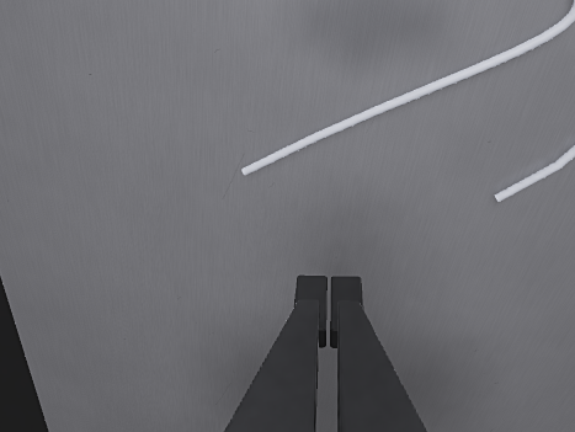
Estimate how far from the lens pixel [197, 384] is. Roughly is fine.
~37 centimeters
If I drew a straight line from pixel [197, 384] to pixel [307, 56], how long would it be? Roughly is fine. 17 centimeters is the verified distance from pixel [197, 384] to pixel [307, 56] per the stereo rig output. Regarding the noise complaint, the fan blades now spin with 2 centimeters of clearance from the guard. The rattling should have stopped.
17 centimeters
